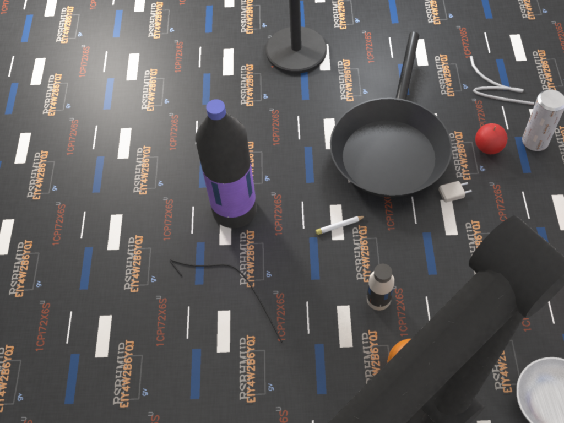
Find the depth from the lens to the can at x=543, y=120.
140.2 centimetres.
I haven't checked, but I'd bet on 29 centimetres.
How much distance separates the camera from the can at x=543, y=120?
140.2 centimetres.
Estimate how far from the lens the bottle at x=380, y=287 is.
124.9 centimetres.
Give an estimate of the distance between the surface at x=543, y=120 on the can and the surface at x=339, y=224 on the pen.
43.8 centimetres.
